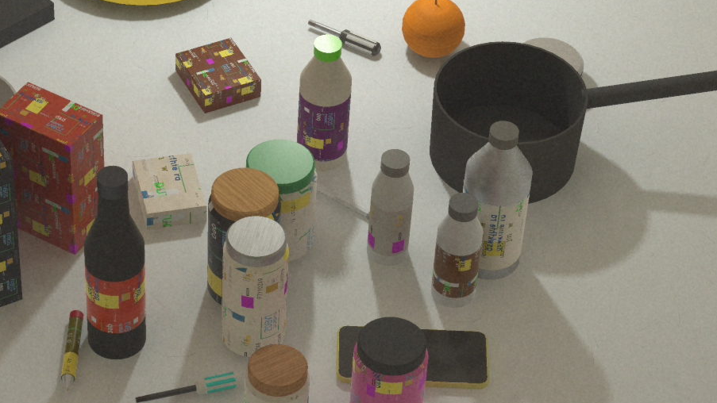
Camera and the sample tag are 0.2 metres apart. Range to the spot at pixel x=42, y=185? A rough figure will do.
2.4 metres

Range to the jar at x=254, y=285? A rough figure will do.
2.3 metres

